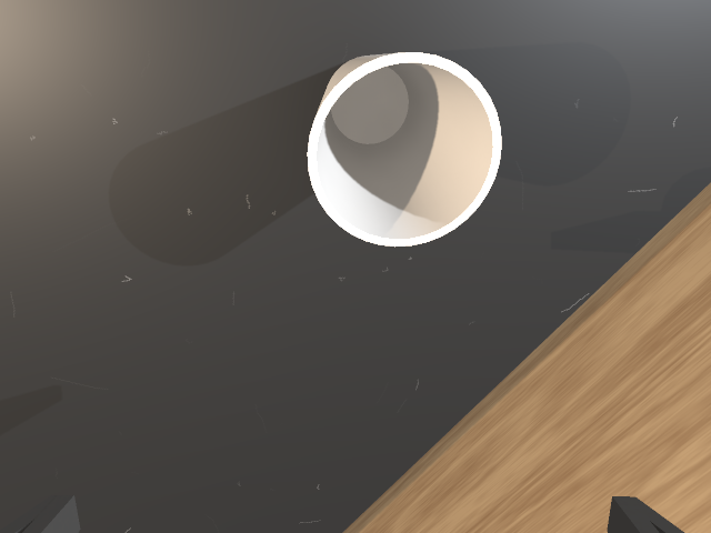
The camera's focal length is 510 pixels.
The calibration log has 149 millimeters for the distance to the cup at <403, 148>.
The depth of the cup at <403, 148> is 149 millimeters.
